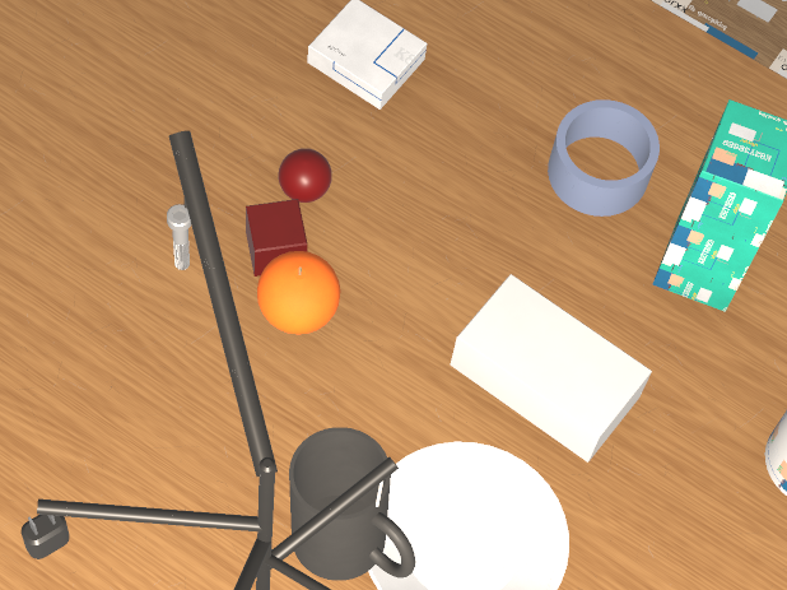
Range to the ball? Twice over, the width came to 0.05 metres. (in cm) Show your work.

Actual size ≈ 5.0 cm (from the question)
Edge pixels: (279, 175), (331, 175)
Size in pixels = 331 - 279 = 52 px
Focal length ≈ 1830 px
Depth = focal length * actual size / size in pixels = 1830 * 5.0 / 52 = 176.0 cm
